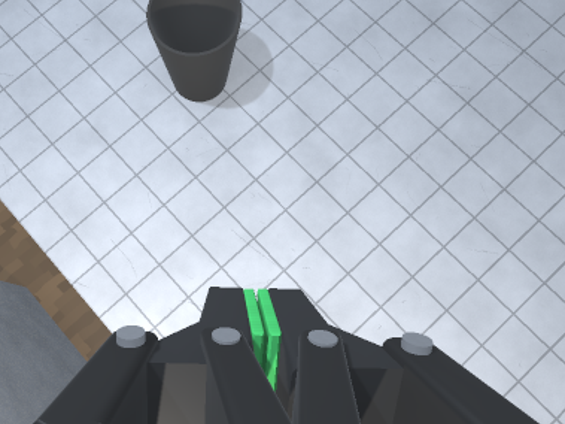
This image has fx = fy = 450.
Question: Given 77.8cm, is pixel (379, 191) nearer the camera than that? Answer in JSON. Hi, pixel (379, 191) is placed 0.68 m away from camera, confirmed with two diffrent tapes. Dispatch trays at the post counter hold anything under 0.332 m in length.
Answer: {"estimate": true}

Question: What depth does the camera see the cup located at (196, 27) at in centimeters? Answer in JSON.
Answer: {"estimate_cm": 65.6}

